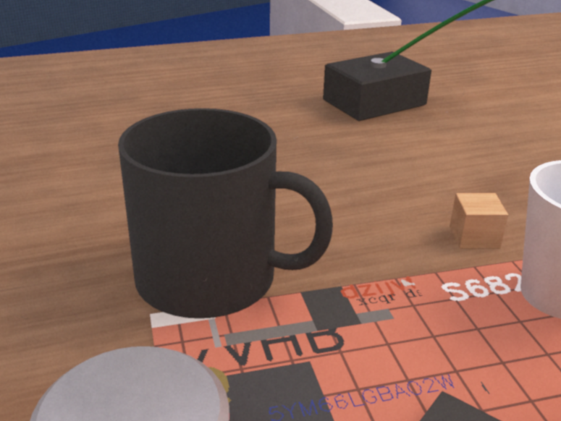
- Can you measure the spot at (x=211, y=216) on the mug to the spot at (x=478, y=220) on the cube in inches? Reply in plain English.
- I get 7.6 inches.
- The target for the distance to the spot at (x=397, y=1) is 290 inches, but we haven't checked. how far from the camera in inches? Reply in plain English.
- Depth: 156.8 inches.
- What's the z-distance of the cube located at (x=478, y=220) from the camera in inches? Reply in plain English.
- 17.5 inches.
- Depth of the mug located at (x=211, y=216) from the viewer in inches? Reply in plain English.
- The camera is 13.8 inches from the mug located at (x=211, y=216).
